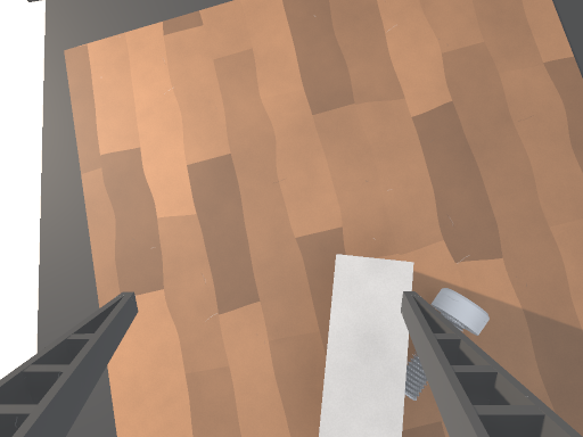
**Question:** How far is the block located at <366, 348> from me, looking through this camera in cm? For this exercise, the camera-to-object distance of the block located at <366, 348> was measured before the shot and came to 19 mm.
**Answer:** That 19 mm doesn't fit this picture. I'd estimate 18.8 cm.

